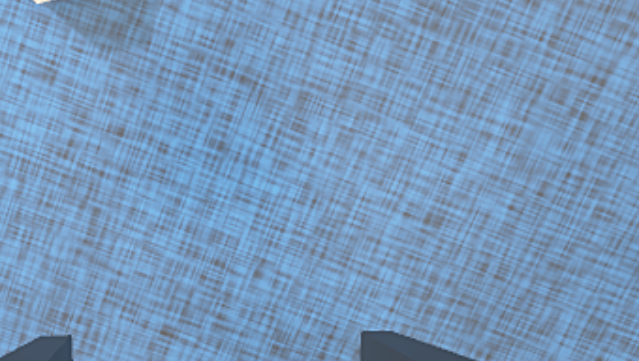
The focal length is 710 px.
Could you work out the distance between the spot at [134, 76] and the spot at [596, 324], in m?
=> 0.19 meters
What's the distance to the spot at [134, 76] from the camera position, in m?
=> 0.24 meters
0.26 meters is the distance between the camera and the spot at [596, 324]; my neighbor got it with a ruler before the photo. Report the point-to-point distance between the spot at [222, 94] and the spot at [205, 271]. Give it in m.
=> 0.059 meters
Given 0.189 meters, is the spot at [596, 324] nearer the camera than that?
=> No
